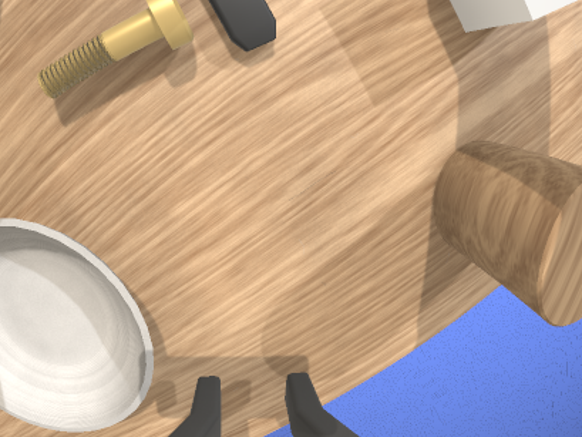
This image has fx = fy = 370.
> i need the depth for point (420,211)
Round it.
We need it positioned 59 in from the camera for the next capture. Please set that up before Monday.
around 6 in
